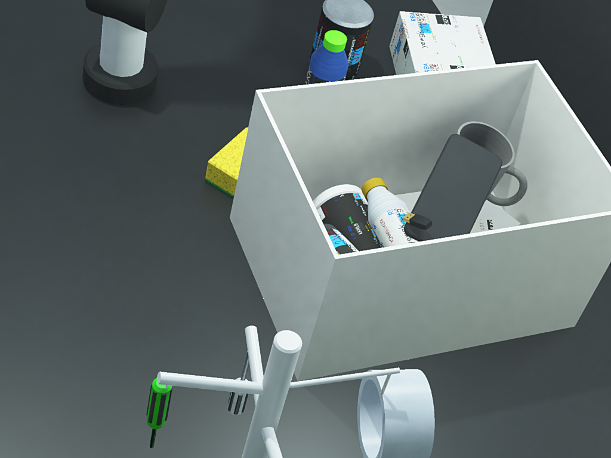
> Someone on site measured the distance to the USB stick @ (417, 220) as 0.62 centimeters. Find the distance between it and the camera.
Roughly 142.9 centimeters. The 0.62 centimeters figure must have the wrong number or unit.
